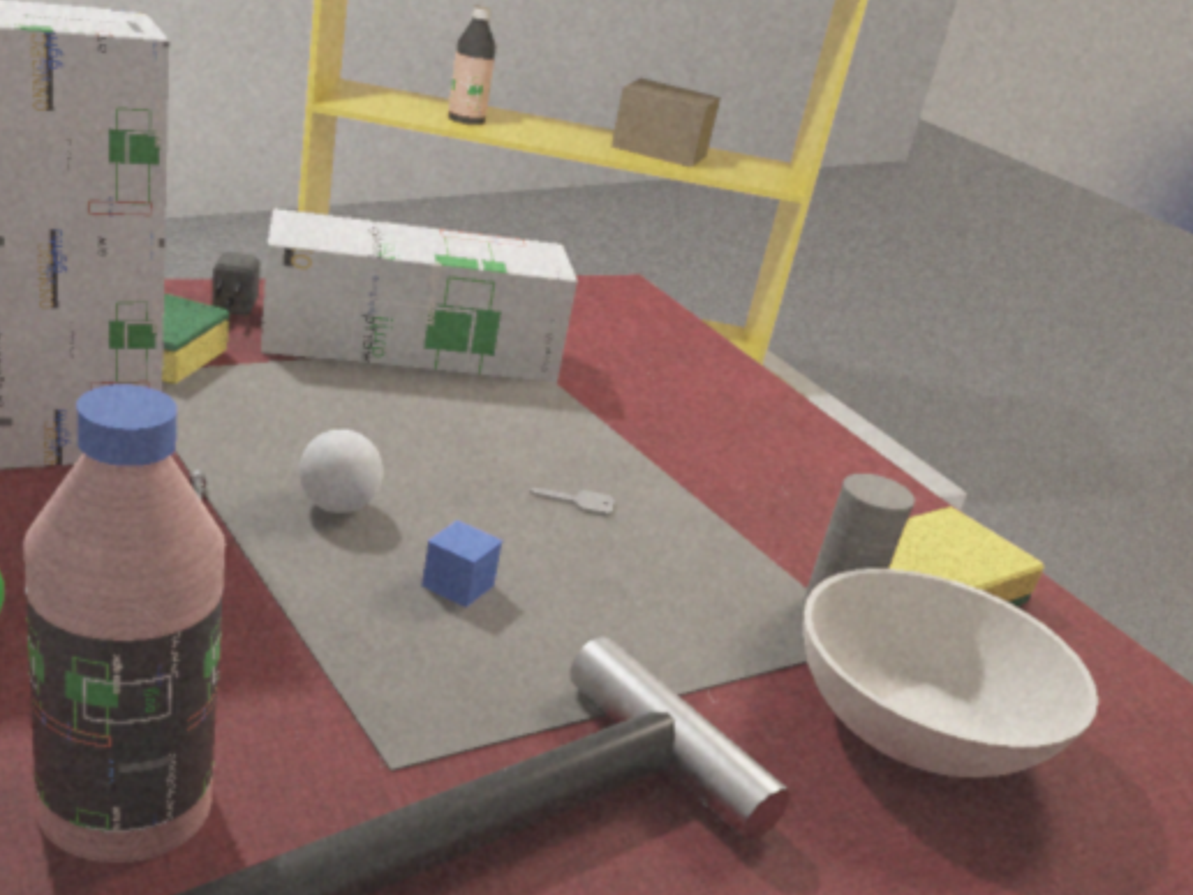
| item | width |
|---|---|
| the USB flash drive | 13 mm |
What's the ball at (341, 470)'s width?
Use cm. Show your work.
Depth ~ 65.7 cm
Edge pixels: (312, 441), (369, 498)
Size in the image = sqrt((369 - 312)**2 + (498 - 441)**2) = 81 px
Focal length ~ 1260 px
True size = depth * size in the image / focal length = 65.7 * 81 / 1260 = 4.2 cm
